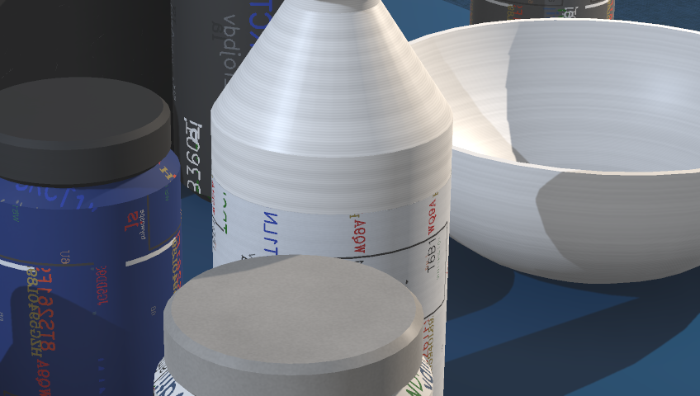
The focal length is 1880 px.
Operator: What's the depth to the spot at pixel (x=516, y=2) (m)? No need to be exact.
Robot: 0.83
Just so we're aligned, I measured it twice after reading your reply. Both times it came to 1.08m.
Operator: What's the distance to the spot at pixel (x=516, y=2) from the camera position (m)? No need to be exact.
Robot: 1.08
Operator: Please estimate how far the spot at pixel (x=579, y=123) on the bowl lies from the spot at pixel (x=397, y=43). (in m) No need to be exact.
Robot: 0.37
